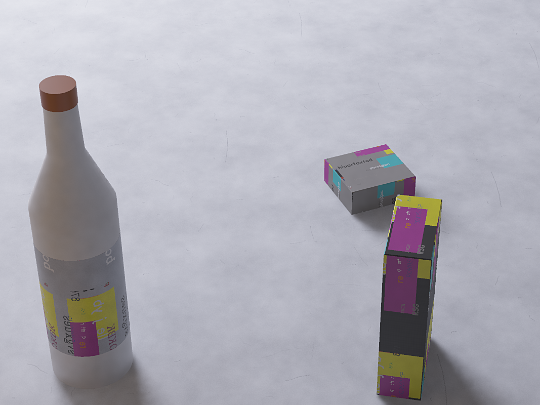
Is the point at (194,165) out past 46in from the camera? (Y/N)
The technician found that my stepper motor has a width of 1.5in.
Y
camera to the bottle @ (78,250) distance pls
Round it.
Roughly 42in
